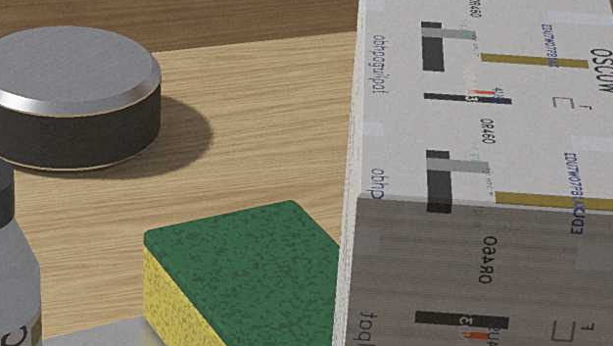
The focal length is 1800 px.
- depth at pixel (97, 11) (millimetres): 3020
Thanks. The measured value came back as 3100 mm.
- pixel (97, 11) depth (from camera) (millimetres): 3100
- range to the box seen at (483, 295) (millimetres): 404
